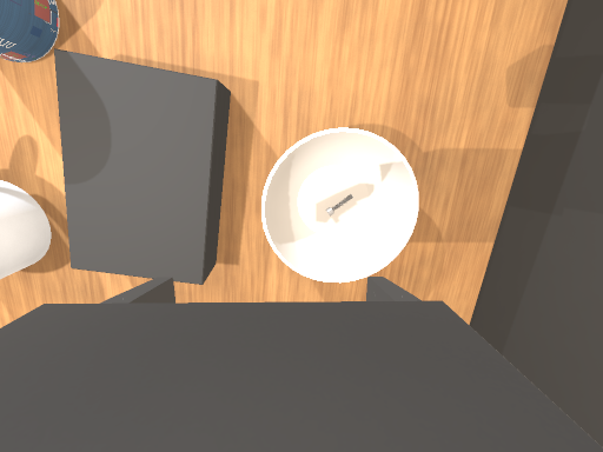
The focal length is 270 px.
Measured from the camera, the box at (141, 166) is 20 cm away.
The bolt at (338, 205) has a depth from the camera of 26 cm.
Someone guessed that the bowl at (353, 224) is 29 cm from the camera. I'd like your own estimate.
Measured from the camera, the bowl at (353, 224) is 27 cm away.
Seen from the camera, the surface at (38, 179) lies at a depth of 25 cm.
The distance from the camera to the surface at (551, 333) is 39 cm.
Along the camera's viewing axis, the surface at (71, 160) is 20 cm out.
